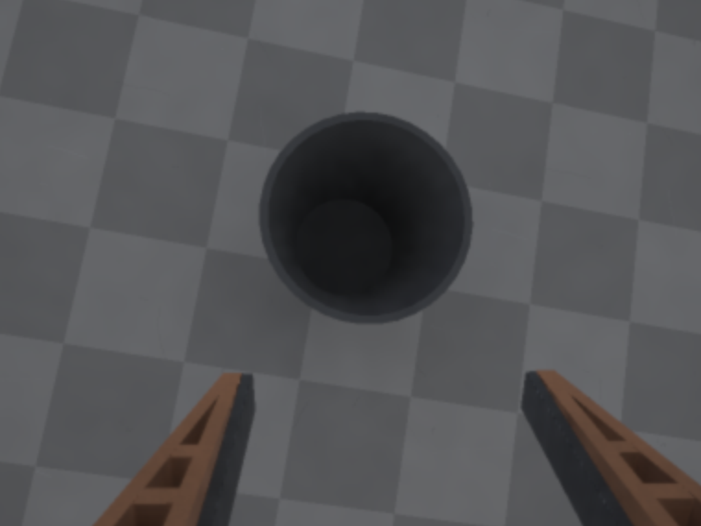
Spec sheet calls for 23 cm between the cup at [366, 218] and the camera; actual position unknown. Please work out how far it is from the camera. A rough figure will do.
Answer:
The z-distance from the camera to the cup at [366, 218] is 26 cm.
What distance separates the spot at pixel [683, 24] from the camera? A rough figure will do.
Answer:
Measured from the camera, the spot at pixel [683, 24] is 30 cm away.
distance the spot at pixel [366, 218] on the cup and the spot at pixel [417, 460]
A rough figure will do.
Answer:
From the spot at pixel [366, 218] on the cup to the spot at pixel [417, 460] it is 12 cm.
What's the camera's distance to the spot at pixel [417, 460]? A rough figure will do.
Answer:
The camera sees the spot at pixel [417, 460] at a depth of 25 cm.
